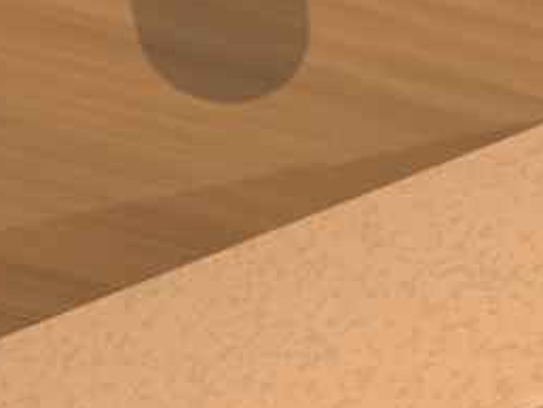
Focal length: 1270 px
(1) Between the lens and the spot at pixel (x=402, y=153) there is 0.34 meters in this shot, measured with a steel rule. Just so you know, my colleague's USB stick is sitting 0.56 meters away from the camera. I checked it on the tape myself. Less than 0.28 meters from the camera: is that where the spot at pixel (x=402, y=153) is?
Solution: no
